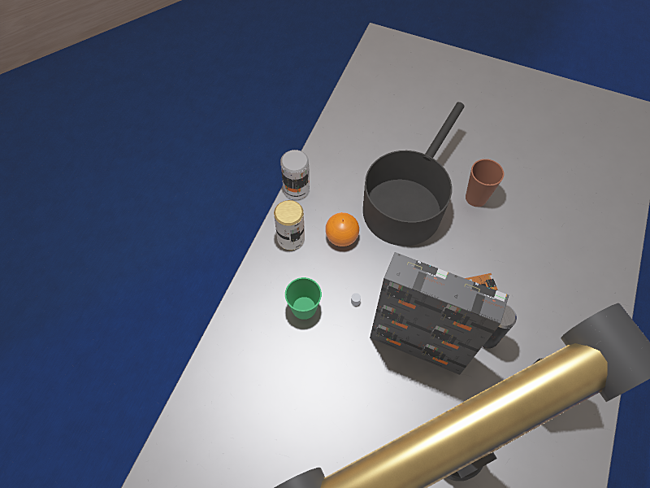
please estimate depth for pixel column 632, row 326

606 millimetres

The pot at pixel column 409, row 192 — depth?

1410 millimetres

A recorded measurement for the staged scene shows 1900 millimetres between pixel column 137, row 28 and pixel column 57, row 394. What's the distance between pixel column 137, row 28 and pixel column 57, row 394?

1900 millimetres

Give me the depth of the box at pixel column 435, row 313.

968 millimetres

